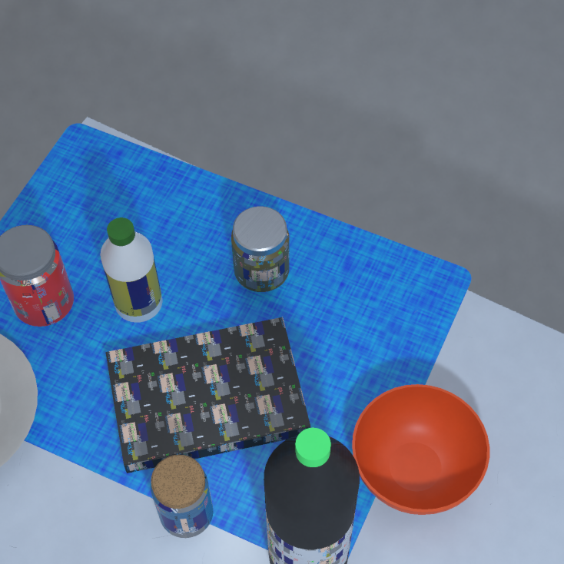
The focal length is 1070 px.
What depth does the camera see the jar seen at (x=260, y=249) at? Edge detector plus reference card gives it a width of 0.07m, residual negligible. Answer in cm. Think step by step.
Real size = 7.0 cm, as given
Endpoints: (232, 250), (288, 248)
Size in pixels = √((288 - 232)² + (250 - 248)²) = 56 px
Distance from the camera = focal length · real size / size in pixels = 1070 · 7.0 / 56 = 133.8 cm
